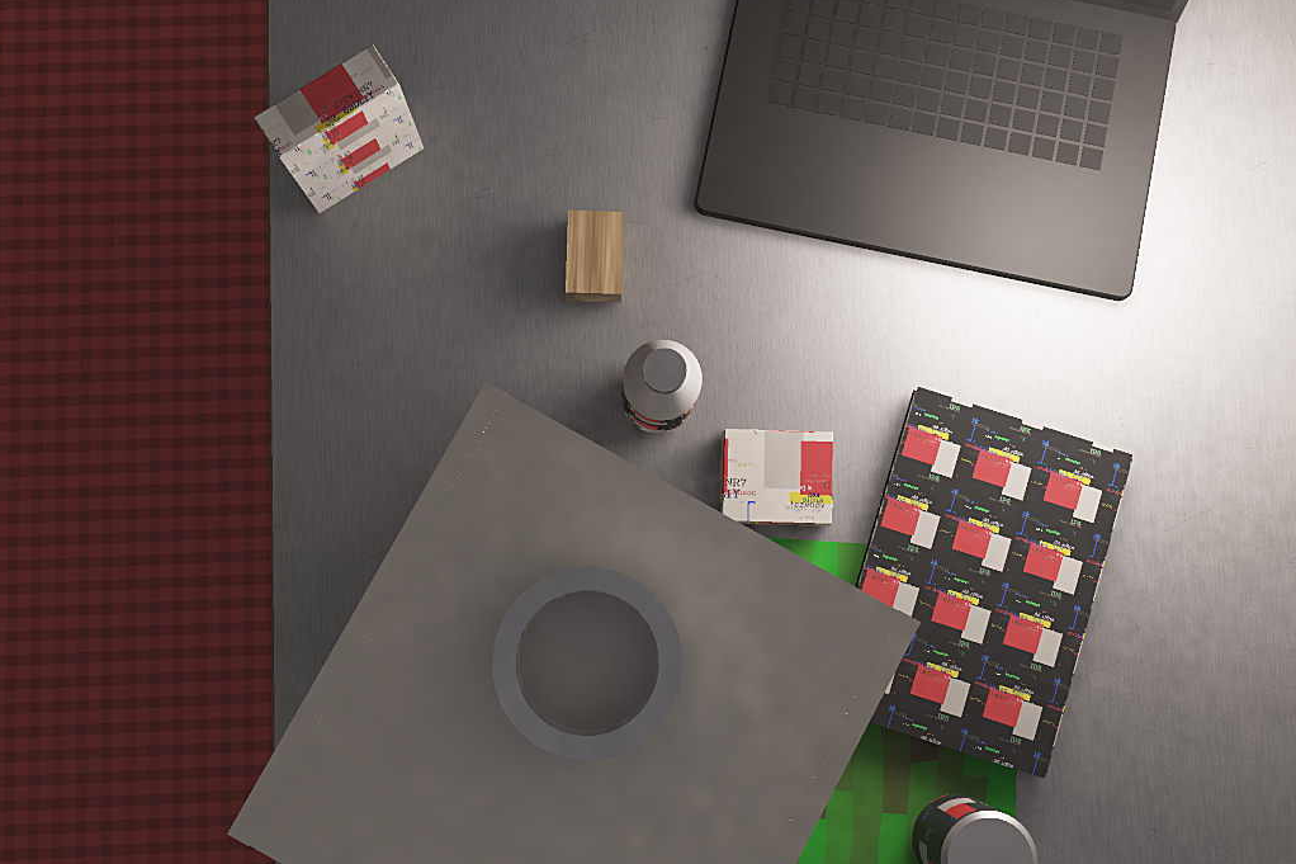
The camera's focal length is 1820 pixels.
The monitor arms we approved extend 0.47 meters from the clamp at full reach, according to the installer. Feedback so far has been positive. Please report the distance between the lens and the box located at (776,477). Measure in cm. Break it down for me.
Actual size ≈ 8.3 cm
Endpoints: (720, 475), (832, 479)
Size in pixels = √((832 − 720)² + (479 − 475)²) = 112 px
Distance from the camera = focal length × actual size / size in pixels = 1820 × 8.3 / 112 = 134.9 cm
